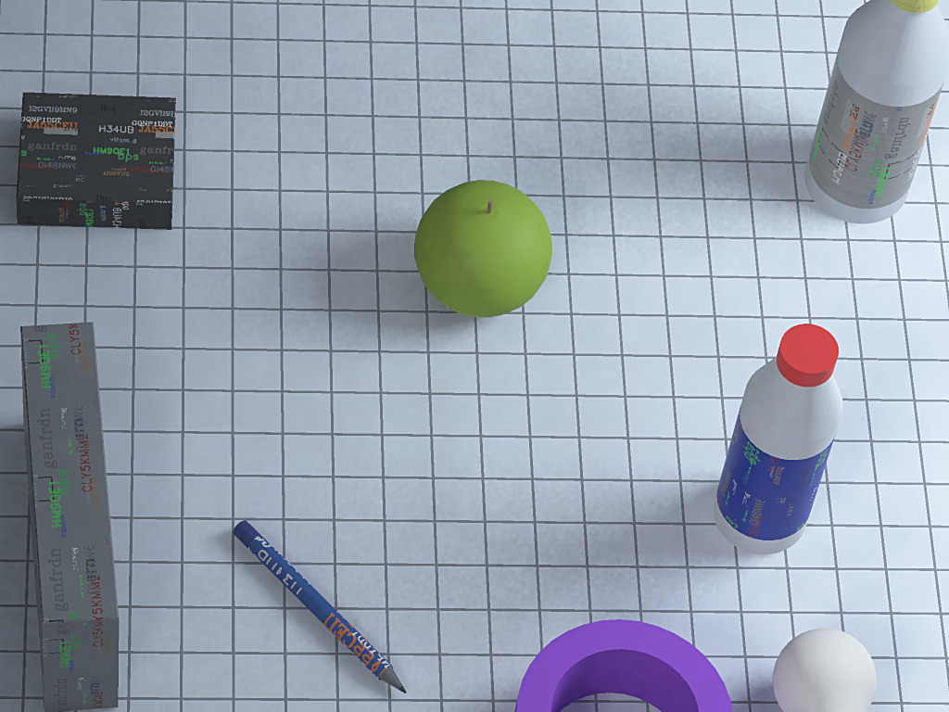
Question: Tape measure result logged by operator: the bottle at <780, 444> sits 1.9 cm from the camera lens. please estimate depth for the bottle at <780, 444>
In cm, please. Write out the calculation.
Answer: 1.9 cm can't be right, so I'll go by the picture.
True span ≈ 5.1 cm
Opposite edges: (735, 423), (829, 453)
Span in the image = √((829 − 735)² + (453 − 423)²) = 99 px
Focal length ≈ 3620 px
Distance = focal length × true span ÷ span in the image = 3620 × 5.1 ÷ 99 = 186.5 cm
